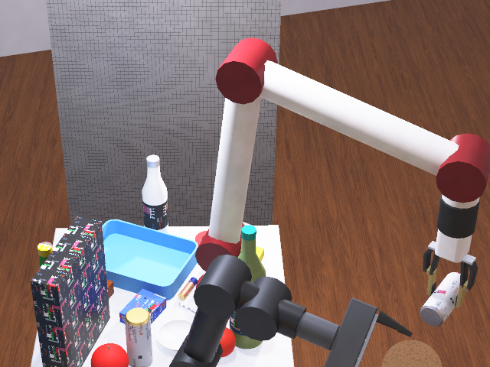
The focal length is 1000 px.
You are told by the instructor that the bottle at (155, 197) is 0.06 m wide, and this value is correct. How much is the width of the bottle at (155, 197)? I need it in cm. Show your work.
Actual size ≈ 6.0 cm (from the question)
Answer: 6.0 cm
